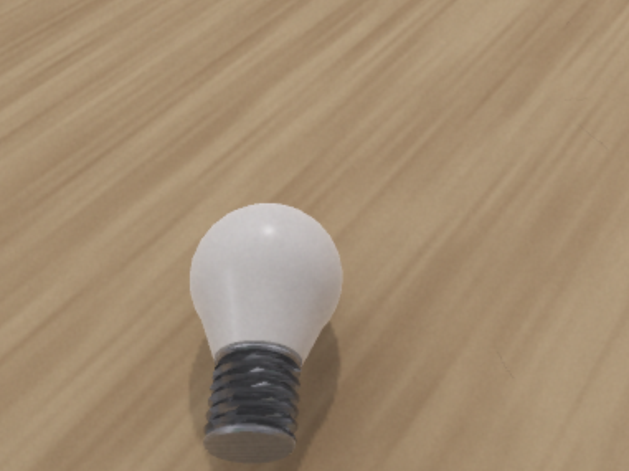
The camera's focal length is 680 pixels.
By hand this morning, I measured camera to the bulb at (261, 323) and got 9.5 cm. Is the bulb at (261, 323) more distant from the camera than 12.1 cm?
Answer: no
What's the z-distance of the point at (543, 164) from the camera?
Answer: 13.5 cm
